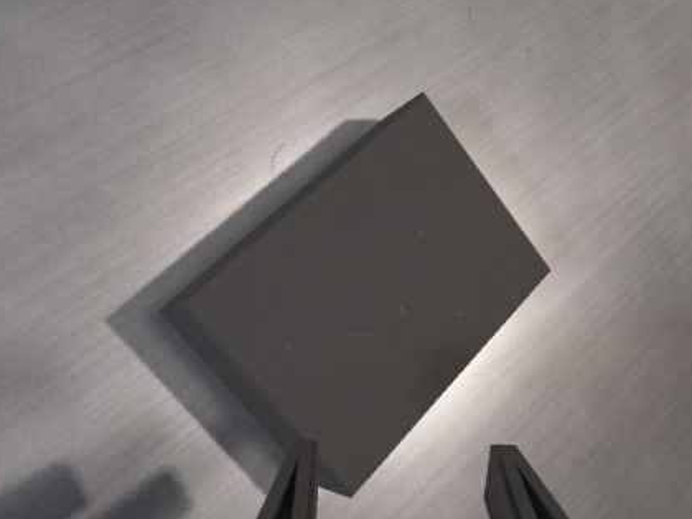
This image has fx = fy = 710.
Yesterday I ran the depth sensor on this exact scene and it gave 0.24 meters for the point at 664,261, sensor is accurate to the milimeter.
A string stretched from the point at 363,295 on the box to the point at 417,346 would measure 0.02 meters.
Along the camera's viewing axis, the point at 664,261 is 0.24 meters out.
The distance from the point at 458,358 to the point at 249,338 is 0.05 meters.
